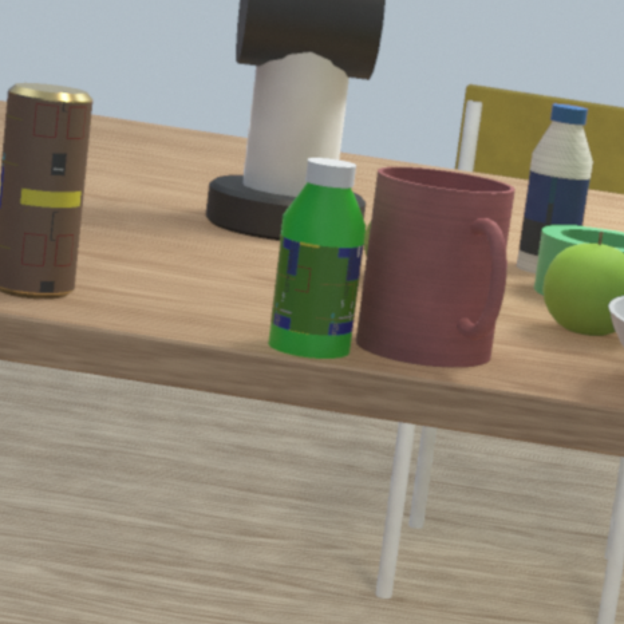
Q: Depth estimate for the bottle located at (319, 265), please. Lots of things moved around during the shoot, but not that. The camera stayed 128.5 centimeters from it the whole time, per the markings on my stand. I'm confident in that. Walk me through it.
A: Distance = 128.5 cm (from the question)
Answer: 128.5 cm
